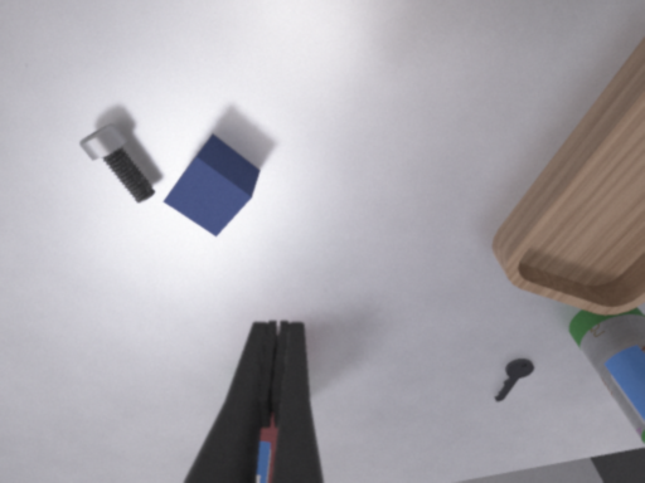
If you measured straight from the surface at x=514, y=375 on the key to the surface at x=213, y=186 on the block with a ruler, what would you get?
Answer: Roughly 25.9 cm
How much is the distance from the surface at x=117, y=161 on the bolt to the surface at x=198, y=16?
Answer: Roughly 7.6 cm
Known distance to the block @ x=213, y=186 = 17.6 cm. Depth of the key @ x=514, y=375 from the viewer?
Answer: Roughly 29.5 cm
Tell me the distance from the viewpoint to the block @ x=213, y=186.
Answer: 17.6 cm
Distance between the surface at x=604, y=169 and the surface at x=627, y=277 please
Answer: Roughly 7.8 cm
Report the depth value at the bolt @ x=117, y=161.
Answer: Roughly 18.8 cm
